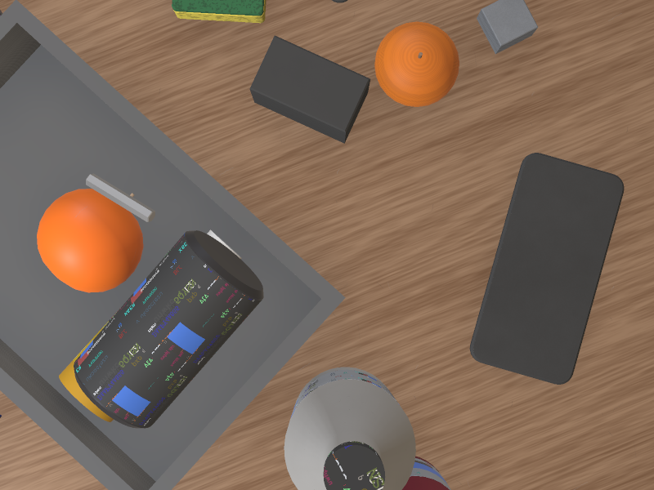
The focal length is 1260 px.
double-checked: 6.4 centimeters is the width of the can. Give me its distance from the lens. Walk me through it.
Actual size ≈ 6.4 cm (from the question)
Edges: (129, 298), (204, 364)
Size in the image = √((204 − 129)² + (364 − 298)²) = 100 px
Depth = focal length × actual size ÷ size in the image = 1260 × 6.4 ÷ 100 = 80.6 cm
